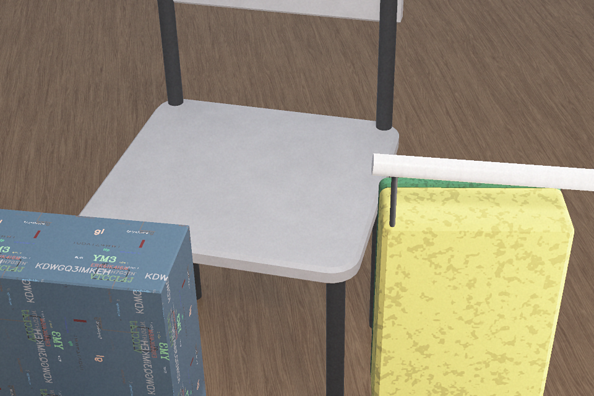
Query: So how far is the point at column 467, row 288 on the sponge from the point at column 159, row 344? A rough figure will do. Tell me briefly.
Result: approx 16 centimeters
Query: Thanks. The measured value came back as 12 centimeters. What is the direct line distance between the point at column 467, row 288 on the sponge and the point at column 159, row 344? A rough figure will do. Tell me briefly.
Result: Based on your figure, 12 centimeters.
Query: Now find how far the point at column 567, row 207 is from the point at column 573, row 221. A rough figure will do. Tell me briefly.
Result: Straight line: 4 centimeters.
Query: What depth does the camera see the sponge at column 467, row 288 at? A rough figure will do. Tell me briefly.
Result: Depth: 28 centimeters.
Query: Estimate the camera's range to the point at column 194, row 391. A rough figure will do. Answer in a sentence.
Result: That's 39 centimeters.
